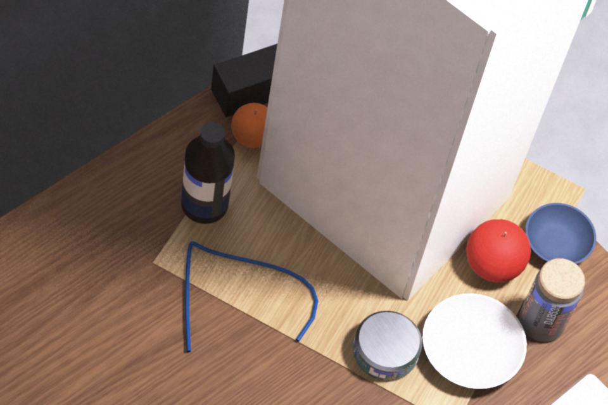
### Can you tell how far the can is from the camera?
It's 2.27m away.

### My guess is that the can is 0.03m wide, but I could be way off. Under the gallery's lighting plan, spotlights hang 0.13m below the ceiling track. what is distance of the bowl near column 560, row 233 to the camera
I'd say 2.41m.

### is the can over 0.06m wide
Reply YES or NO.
YES

